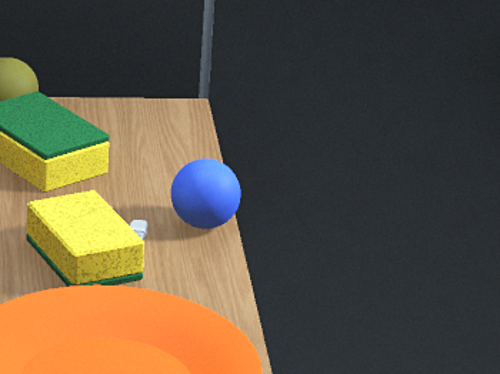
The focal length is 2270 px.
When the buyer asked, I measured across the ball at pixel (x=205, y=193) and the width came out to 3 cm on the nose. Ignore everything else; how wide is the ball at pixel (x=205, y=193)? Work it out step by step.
Real size = 3.0 cm (given)
Answer: 3.0 cm
